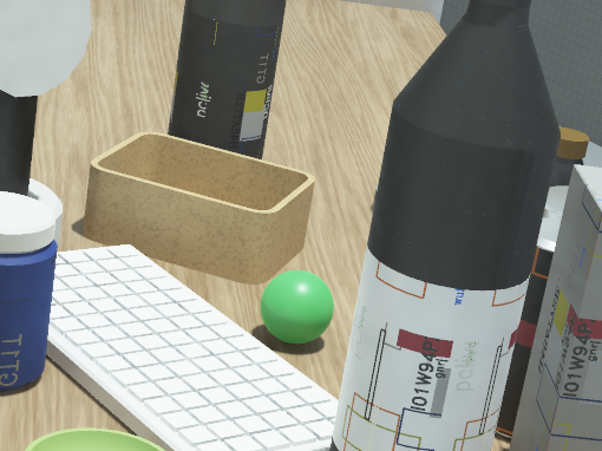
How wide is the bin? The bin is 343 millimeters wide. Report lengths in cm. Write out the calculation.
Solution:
Physical size = 34.3 cm (your figure)
So the width is 34.3 cm.
